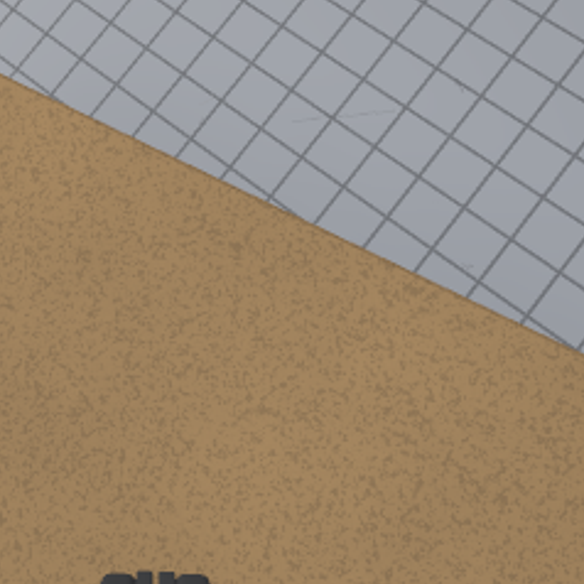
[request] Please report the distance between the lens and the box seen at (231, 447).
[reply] approx. 5.7 inches
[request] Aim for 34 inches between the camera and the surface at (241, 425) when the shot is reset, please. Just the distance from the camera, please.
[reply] approx. 5.7 inches
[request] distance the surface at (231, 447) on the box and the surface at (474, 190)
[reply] approx. 3 inches
